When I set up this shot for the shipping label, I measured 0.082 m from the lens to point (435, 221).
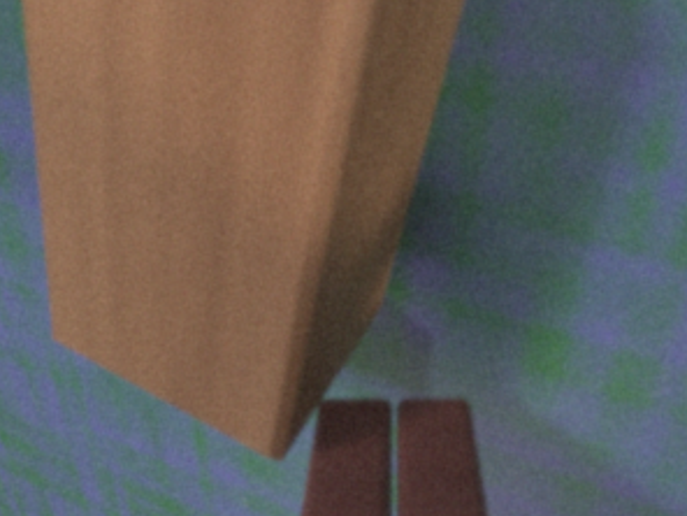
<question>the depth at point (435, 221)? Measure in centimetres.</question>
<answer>8.2</answer>
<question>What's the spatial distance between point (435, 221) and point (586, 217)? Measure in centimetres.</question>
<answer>1.9</answer>
